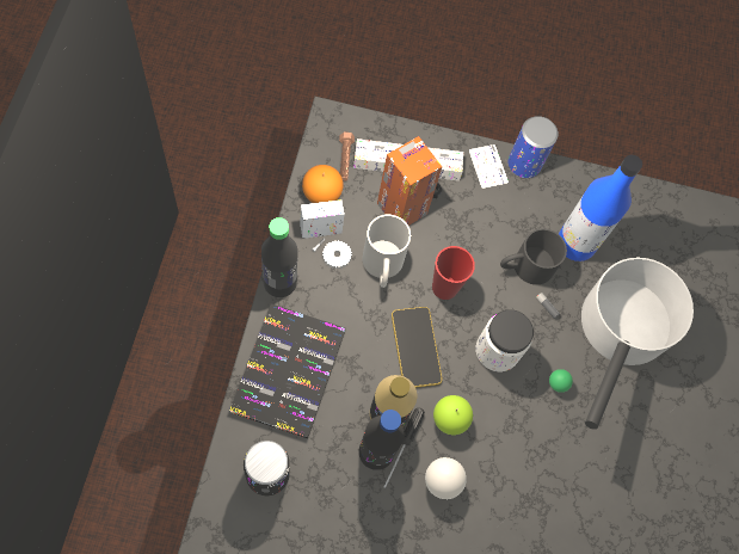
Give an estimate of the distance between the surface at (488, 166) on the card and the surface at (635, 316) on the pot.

about 0.39 m

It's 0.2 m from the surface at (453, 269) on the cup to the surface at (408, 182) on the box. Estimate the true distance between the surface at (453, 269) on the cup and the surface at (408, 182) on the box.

0.2 m

